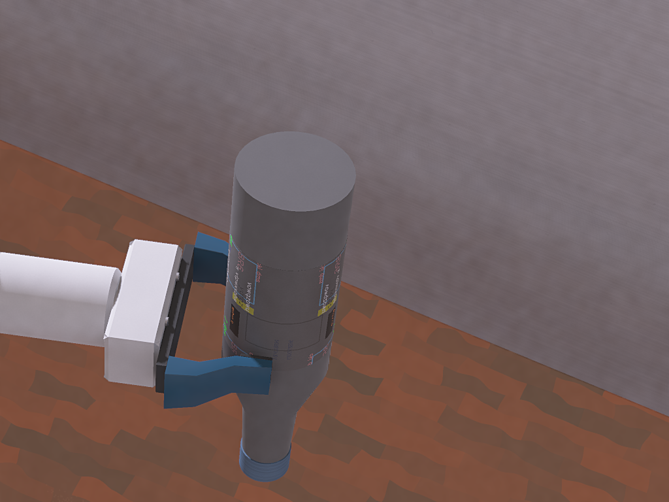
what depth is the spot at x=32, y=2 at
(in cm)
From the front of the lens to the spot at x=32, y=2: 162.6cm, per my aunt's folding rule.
162.6 centimetres
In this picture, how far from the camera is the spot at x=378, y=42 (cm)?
141.7 centimetres
